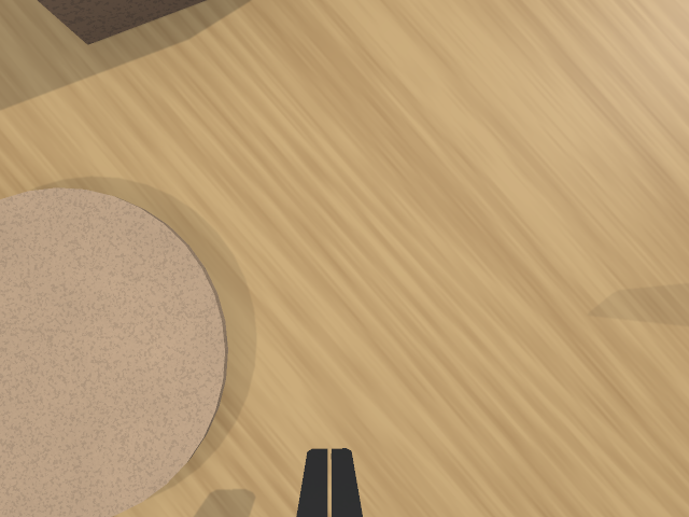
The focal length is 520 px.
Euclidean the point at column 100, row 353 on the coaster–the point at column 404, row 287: 94 millimeters
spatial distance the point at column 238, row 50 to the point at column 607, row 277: 135 millimeters
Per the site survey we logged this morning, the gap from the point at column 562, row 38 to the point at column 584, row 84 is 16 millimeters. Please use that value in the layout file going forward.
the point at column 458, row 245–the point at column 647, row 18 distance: 92 millimeters
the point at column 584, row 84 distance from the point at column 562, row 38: 16 millimeters
